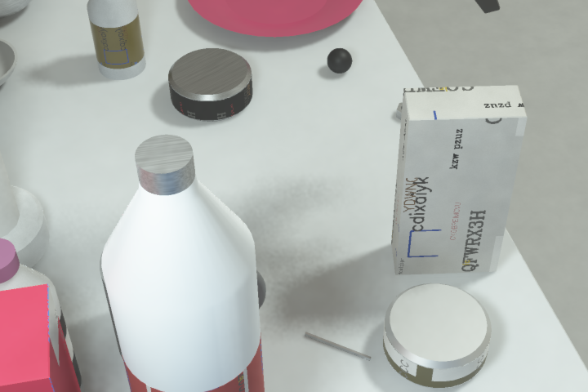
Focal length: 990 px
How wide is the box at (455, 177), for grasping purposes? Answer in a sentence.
My estimate is 9.2 centimeters.
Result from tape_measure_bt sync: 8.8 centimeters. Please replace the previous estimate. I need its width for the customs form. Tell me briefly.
8.8 centimeters wide.
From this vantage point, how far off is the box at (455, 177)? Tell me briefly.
Depth: 74.1 centimeters.
